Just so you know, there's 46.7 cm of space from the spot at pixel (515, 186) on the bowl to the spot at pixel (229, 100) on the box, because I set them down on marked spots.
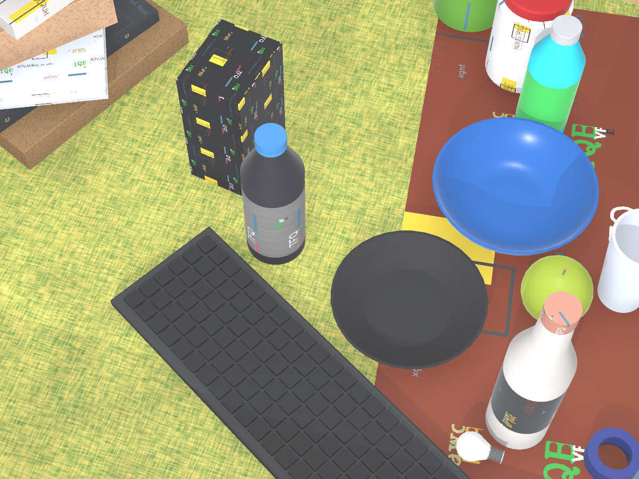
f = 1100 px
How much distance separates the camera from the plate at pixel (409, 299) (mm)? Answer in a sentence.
The camera is 1543 mm from the plate at pixel (409, 299).
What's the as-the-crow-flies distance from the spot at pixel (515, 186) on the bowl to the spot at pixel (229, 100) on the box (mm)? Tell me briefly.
467 mm
